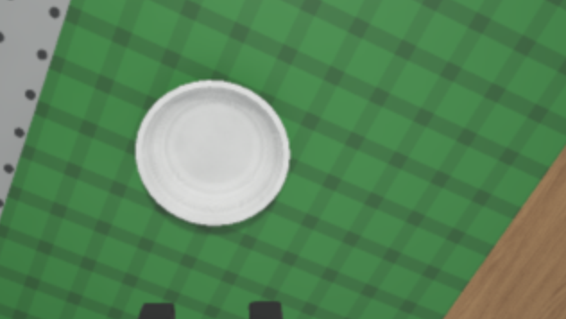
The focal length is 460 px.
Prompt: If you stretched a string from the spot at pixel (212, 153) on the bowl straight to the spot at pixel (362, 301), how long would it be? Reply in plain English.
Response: Roughly 15 cm.

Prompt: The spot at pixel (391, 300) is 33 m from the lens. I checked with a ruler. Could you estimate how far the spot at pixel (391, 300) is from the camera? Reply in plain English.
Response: About 33 cm, going by the photo. Is 33 m a typo?

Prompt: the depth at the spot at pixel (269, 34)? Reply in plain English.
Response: It's roughly 26 cm from the lens.

